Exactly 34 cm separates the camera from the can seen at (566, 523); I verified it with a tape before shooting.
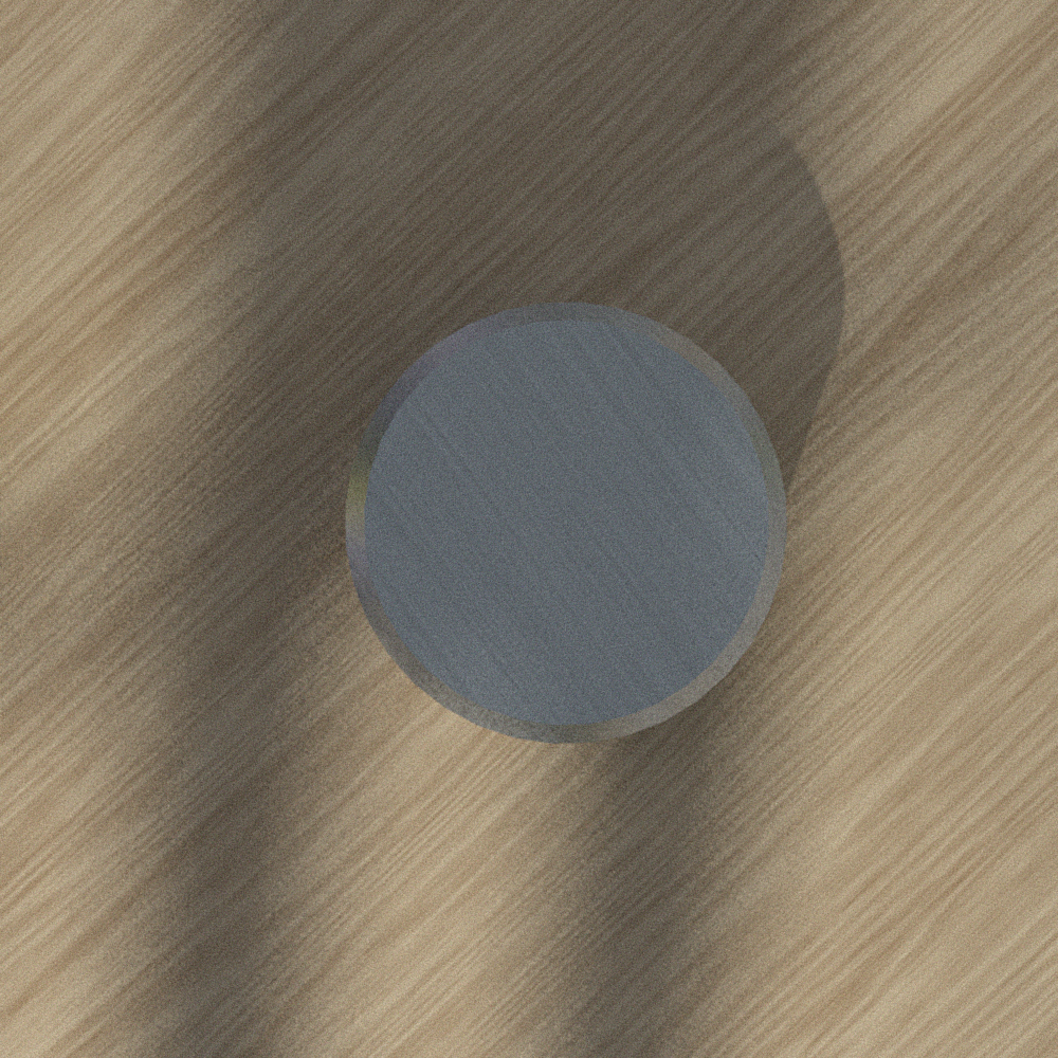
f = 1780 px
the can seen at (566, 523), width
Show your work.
Depth = 34.0 cm, as given
Edges: (357, 453), (774, 592)
Apparent size = sqrt((774 - 357)^2 + (592 - 453)^2) = 440 px
Physical size = depth * apparent size / focal length = 34.0 * 440 / 1780 = 8.4 cm
